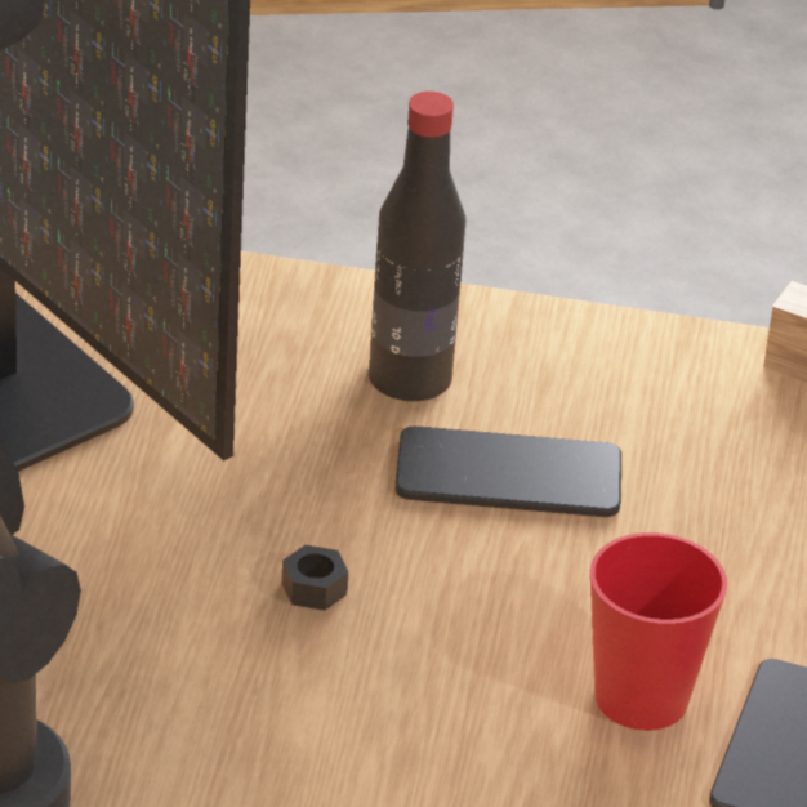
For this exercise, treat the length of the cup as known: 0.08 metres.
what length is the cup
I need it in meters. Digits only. 0.08
